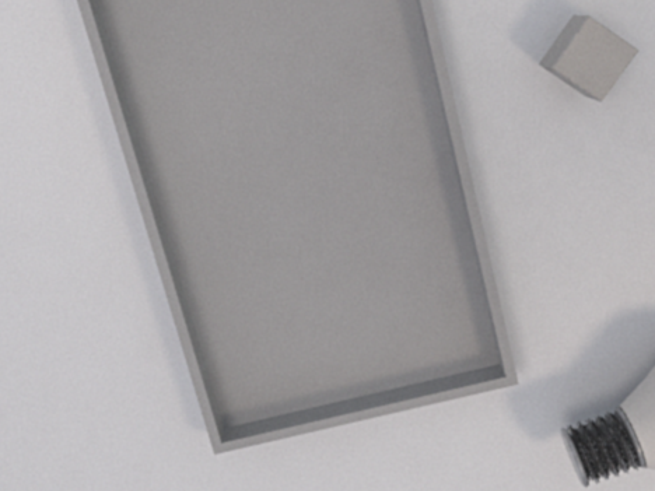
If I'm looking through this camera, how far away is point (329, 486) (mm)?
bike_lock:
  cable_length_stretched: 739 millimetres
417 millimetres
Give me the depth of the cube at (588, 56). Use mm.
345 millimetres
